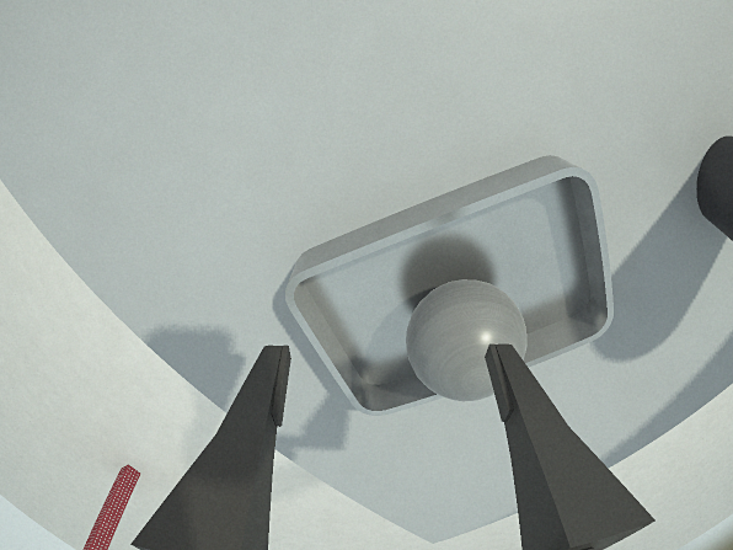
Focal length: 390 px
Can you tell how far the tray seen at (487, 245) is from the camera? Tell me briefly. Roughly 19.2 centimetres.
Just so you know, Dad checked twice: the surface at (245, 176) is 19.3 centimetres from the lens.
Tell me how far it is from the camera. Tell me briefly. It's 19.3 centimetres away.
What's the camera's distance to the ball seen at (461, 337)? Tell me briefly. That's 16.7 centimetres.
